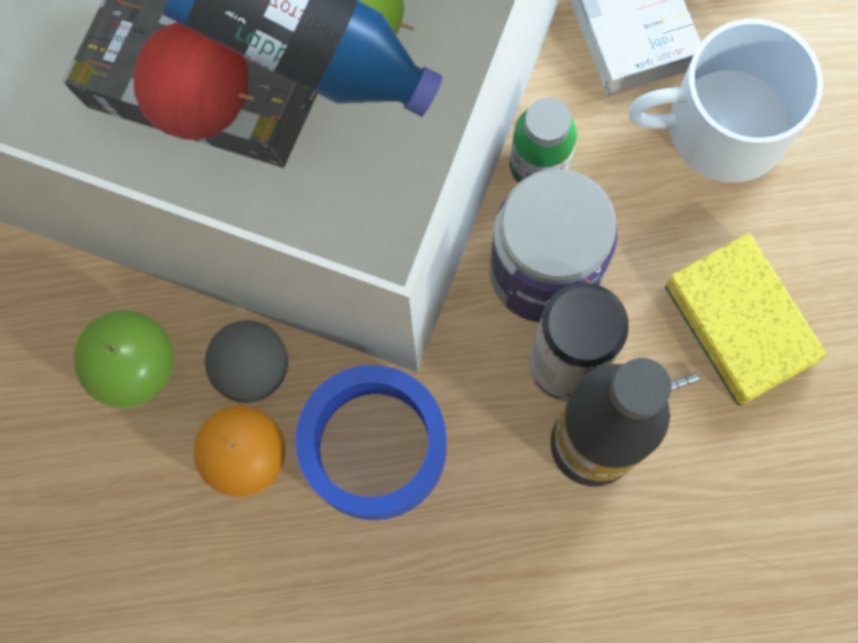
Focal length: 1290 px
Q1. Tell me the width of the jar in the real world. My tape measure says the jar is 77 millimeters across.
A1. 77 millimeters

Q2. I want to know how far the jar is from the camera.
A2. 868 millimeters

